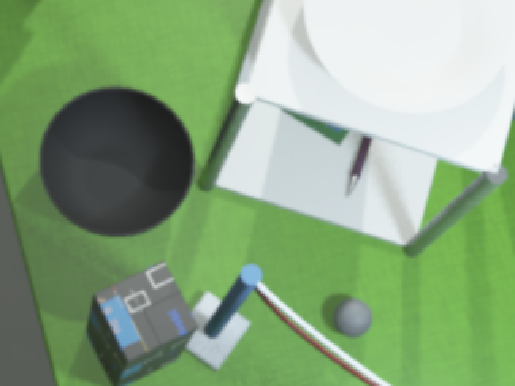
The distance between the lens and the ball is 4.7 feet.
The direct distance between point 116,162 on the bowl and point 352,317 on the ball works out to 0.9 feet.
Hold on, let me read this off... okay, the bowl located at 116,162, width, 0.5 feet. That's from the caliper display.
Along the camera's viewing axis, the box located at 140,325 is 4.1 feet out.
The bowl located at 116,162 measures 0.5 feet across.
